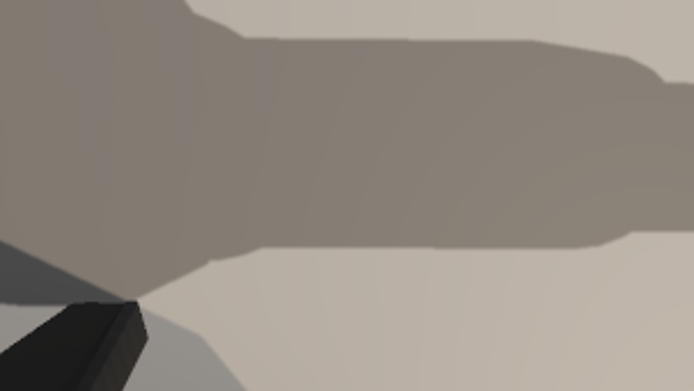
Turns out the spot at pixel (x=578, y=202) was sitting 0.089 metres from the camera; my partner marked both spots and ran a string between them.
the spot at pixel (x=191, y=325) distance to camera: 0.107 metres
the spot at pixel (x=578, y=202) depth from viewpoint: 0.089 metres
